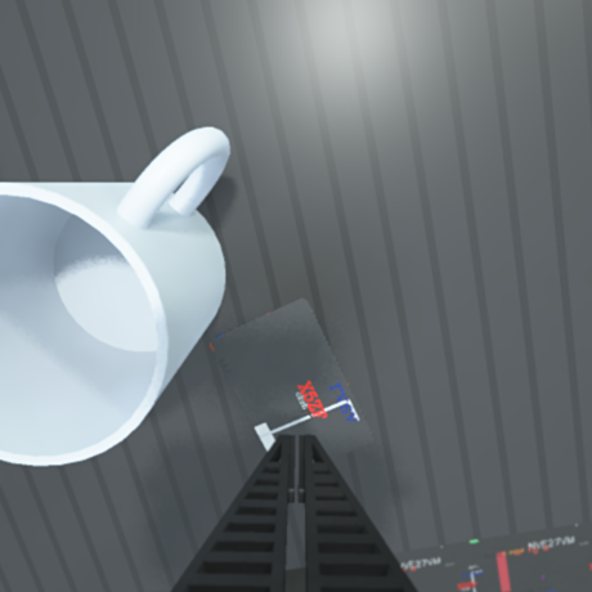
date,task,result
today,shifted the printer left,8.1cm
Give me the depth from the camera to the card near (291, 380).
roughly 21.7cm
